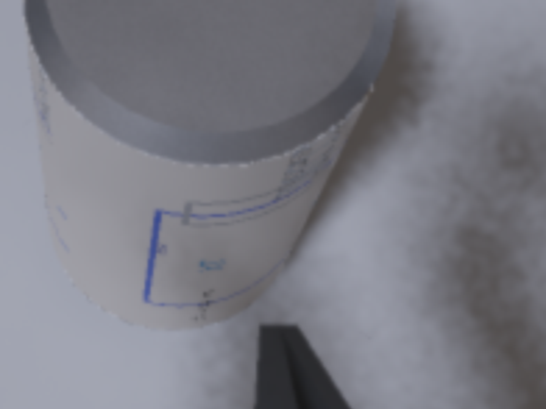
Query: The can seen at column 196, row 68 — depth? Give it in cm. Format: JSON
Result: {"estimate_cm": 19.8}
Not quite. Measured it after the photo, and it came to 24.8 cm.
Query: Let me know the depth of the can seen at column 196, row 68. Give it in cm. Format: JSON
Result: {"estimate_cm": 24.8}
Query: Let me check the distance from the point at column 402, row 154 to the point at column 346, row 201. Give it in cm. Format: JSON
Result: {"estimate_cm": 2.7}
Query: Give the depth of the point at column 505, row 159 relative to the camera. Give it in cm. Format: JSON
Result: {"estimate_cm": 42.2}
